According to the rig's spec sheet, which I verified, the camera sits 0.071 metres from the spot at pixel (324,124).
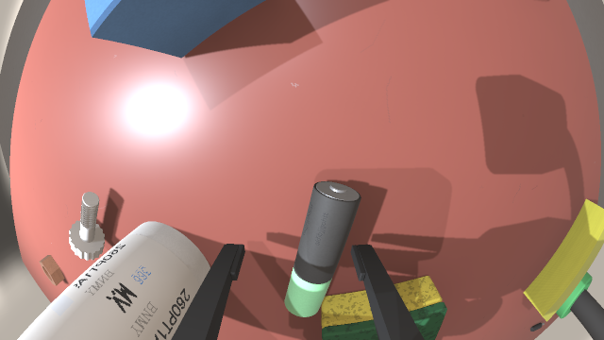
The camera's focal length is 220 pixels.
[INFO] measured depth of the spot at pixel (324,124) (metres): 0.071
